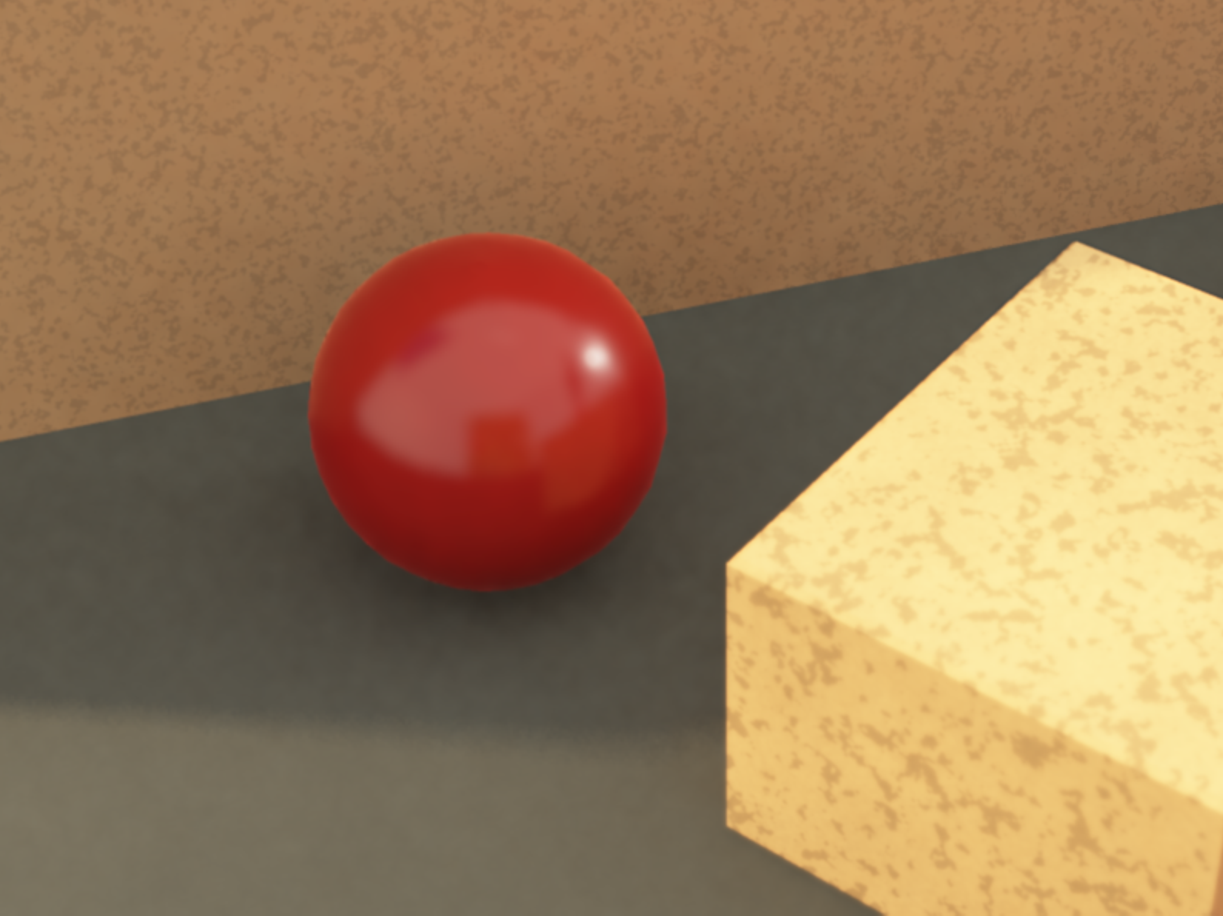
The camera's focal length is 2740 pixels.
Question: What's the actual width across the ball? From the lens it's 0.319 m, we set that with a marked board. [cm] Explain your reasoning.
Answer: Distance from the camera: about 31.9 cm (your figure)
Endpoints: (361, 537), (613, 285)
Size in the image = sqrt((613 - 361)^2 + (537 - 285)^2) = 356 px
True size = distance from the camera * size in the image / focal length = 31.9 * 356 / 2740 = 4.1 cm
